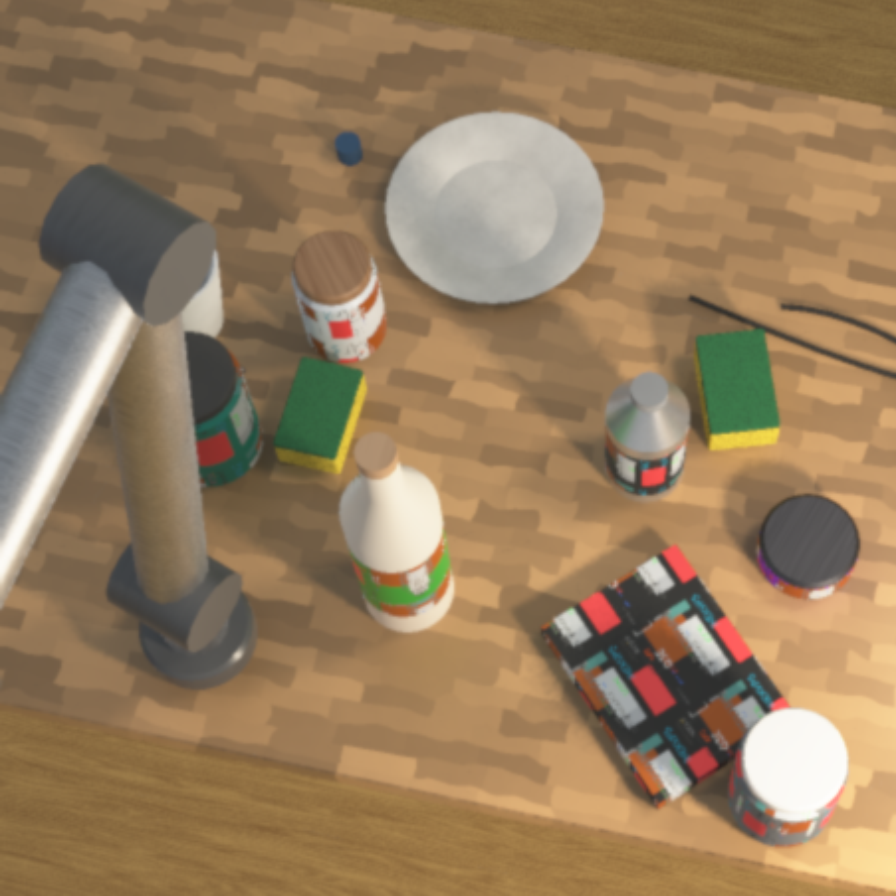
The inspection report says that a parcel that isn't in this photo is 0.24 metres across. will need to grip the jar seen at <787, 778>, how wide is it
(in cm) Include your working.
Distance ≈ 156.6 cm
Opposite edges: (739, 753), (836, 802)
Size in the image = sqrt((836 - 739)^2 + (802 - 753)^2) = 109 px
Focal length ≈ 2080 px
True size = distance * size in the image / focal length = 156.6 * 109 / 2080 = 8.2 cm
